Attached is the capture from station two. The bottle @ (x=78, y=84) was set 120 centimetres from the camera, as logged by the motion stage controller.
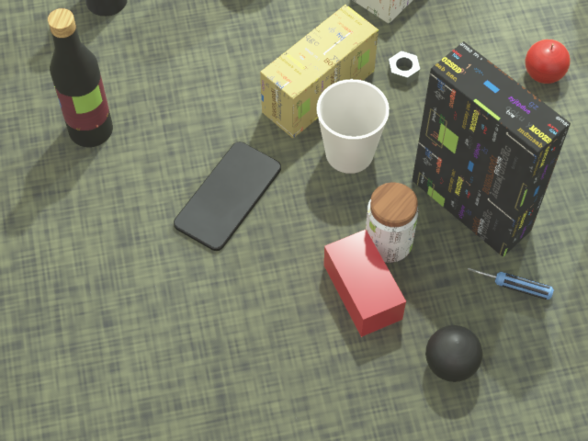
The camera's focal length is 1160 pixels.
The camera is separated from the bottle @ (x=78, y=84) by 120 centimetres.
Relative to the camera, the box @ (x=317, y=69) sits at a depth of 126 centimetres.
